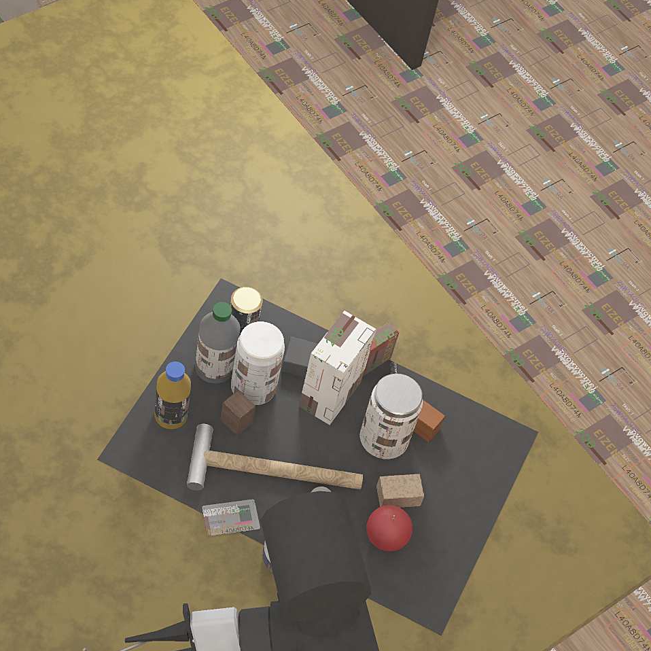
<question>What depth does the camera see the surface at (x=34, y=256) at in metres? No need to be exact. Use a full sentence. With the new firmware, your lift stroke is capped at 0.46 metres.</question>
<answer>The depth of the surface at (x=34, y=256) is 2.6 metres.</answer>
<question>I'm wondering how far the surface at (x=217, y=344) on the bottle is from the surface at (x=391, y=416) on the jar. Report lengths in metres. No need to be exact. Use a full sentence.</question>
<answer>As the crow flies, the surface at (x=391, y=416) on the jar to the surface at (x=217, y=344) on the bottle is 0.3 metres.</answer>
